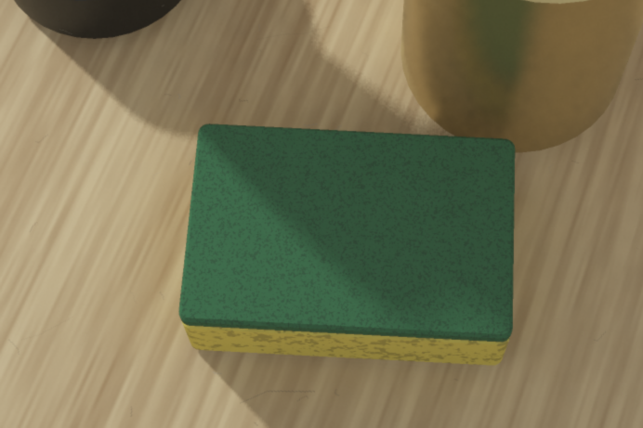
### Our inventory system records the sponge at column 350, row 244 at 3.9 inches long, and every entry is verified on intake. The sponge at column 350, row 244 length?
3.9 inches.

